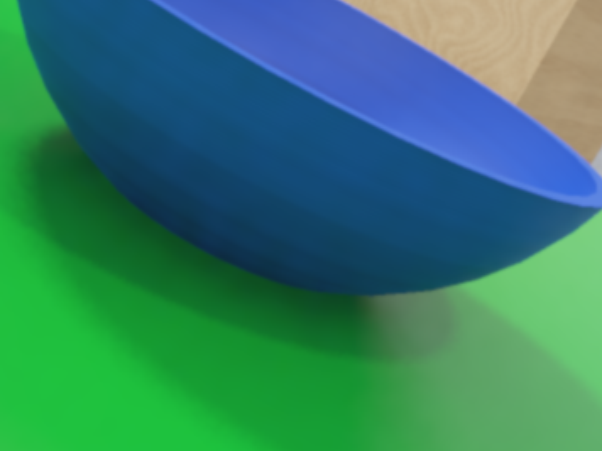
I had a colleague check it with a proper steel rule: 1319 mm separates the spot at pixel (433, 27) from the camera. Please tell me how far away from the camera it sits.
1319 mm.
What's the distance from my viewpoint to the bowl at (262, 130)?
Around 171 mm.
